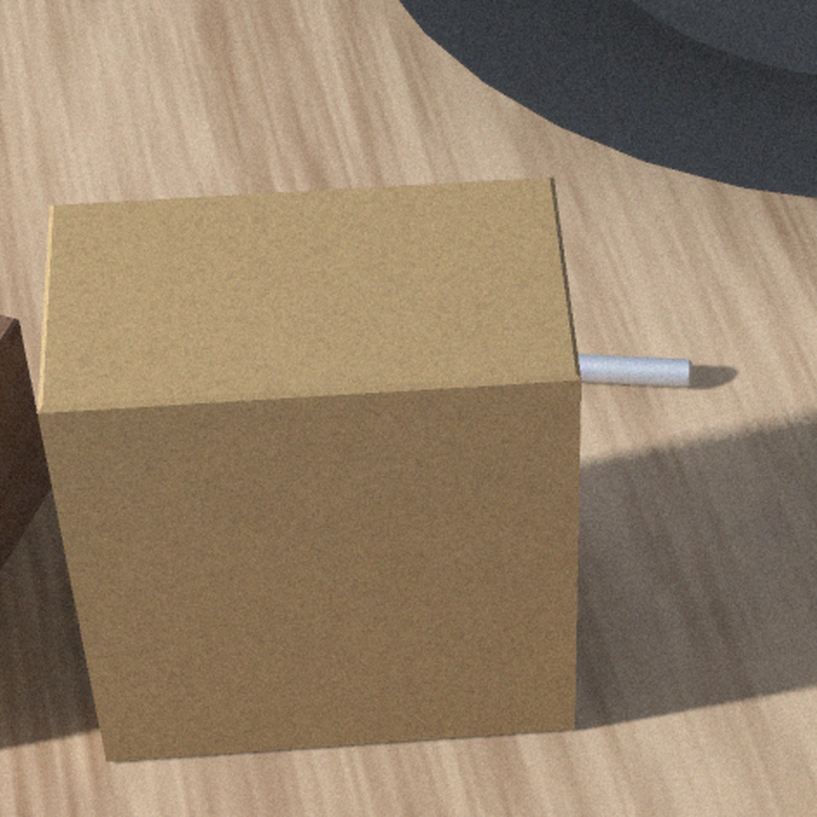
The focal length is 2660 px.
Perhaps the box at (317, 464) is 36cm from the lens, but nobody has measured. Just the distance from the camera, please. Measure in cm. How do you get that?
Physical size ≈ 8.2 cm
Edge pixels: (53, 484), (578, 455)
Size in the image = sqrt((578 - 53)^2 + (484 - 455)^2) = 526 px
Distance = focal length * physical size / size in the image = 2660 * 8.2 / 526 = 41.5 cm
